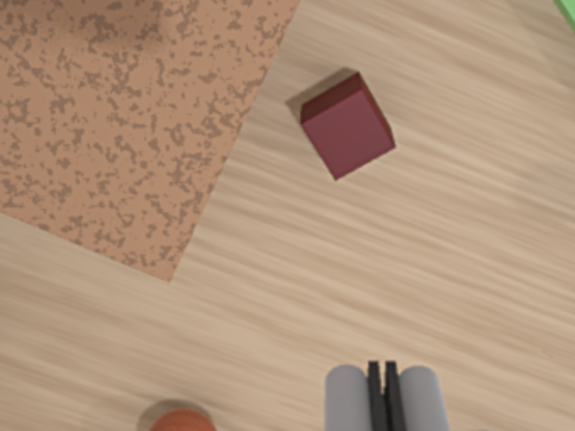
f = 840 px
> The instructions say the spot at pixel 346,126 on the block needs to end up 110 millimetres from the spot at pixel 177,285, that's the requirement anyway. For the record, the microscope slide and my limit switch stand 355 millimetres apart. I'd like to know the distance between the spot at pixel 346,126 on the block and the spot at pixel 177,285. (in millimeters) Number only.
129
